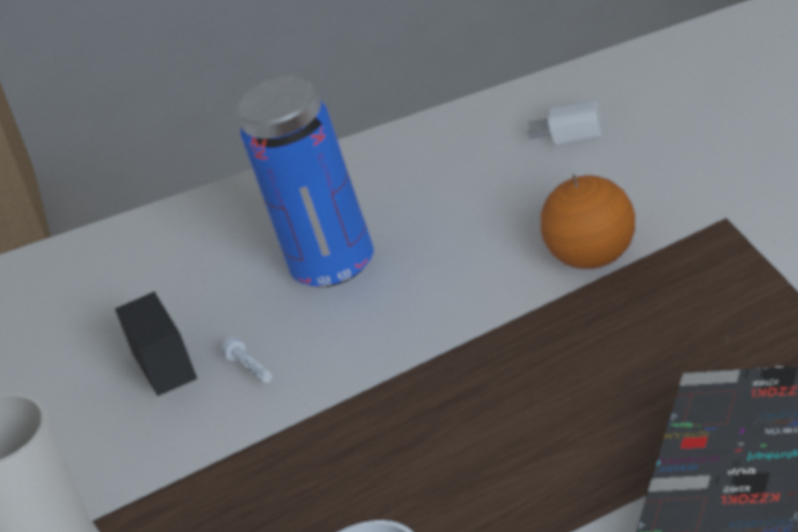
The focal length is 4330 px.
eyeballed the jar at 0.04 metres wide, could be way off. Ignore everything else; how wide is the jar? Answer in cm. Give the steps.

Distance: about 304.4 cm
Edges: (262, 196), (345, 167)
Apparent span = sqrt((345 - 262)^2 + (196 - 167)^2) = 88 px
Actual span = distance * apparent span / focal length = 304.4 * 88 / 4330 = 6.2 cm
